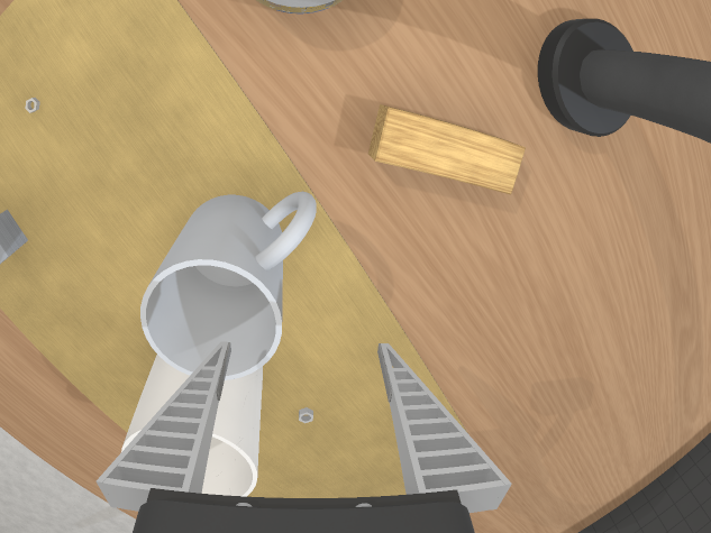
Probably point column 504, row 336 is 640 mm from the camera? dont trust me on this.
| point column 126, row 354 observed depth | 319 mm |
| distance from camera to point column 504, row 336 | 371 mm |
